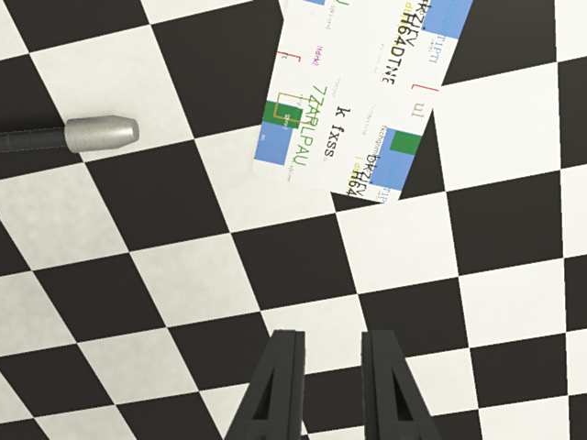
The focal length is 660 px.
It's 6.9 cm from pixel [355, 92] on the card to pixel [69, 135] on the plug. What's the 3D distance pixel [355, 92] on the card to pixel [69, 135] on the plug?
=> 6.9 cm
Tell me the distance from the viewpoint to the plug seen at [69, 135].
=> 16 cm
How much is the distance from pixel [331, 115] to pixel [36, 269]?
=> 9.8 cm
